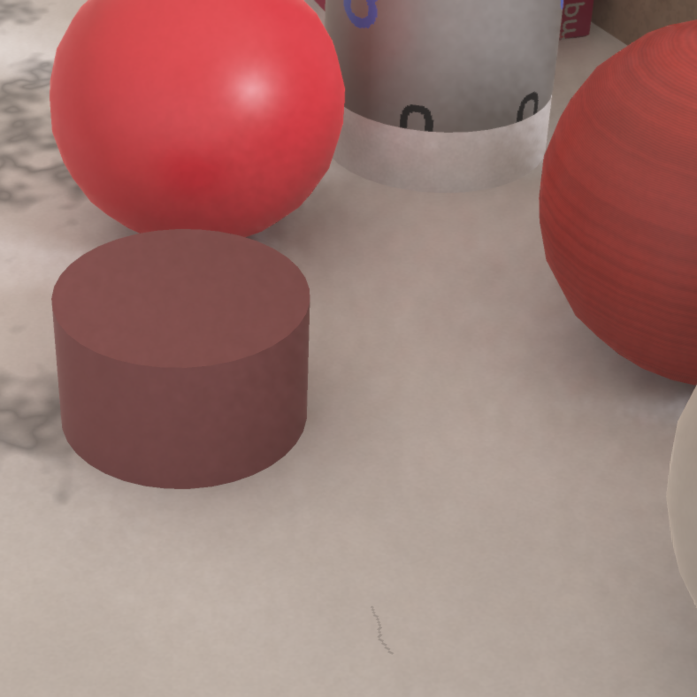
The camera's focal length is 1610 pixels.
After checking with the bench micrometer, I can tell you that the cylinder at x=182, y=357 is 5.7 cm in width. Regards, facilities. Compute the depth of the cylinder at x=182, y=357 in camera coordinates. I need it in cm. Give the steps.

True span: about 5.7 cm (given)
Endpoints: (57, 359), (308, 359)
Span in the image = 308 - 57 = 251 px
Depth = focal length * true span / span in the image = 1610 * 5.7 / 251 = 36.6 cm
